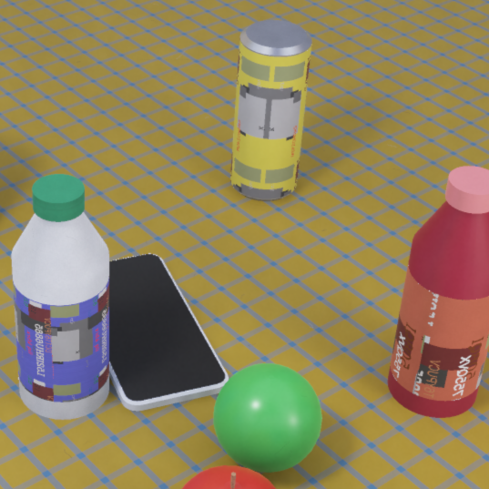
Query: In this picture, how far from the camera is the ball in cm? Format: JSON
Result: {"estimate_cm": 71.9}
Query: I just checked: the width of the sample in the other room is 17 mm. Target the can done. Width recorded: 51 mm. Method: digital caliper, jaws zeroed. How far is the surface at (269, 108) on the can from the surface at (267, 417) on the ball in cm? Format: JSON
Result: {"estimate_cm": 29.4}
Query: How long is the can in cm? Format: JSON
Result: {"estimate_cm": 13.9}
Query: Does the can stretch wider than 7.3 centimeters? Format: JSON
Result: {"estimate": false}
